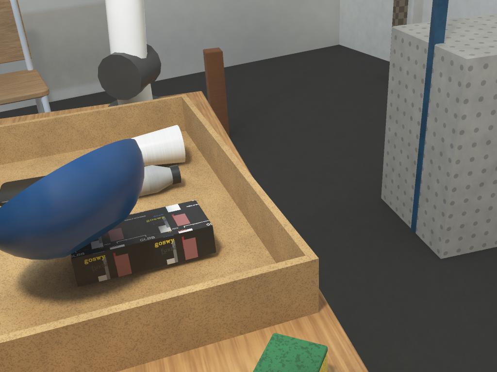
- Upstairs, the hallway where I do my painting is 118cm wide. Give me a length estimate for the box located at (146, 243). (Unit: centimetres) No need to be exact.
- 18cm
